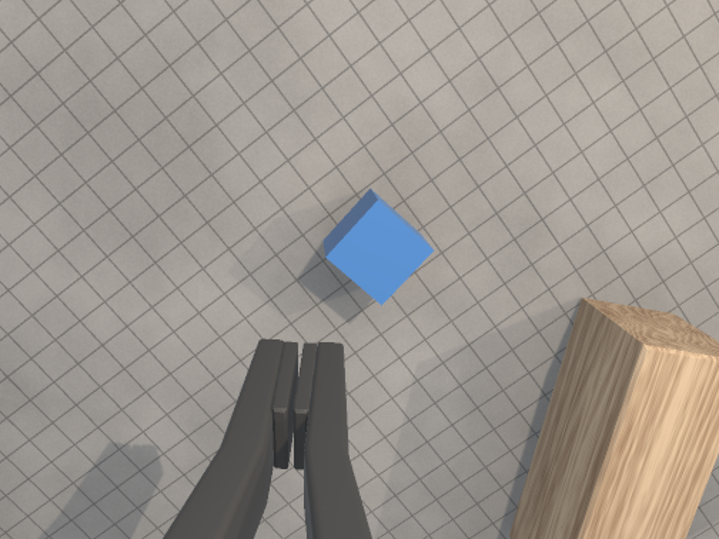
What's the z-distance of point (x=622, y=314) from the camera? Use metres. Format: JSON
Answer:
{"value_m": 0.263}
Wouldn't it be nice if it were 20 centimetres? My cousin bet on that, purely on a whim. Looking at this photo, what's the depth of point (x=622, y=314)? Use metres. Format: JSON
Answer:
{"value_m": 0.263}
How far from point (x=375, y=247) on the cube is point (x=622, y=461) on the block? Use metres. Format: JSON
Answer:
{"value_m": 0.113}
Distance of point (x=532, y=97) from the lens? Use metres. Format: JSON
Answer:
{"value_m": 0.256}
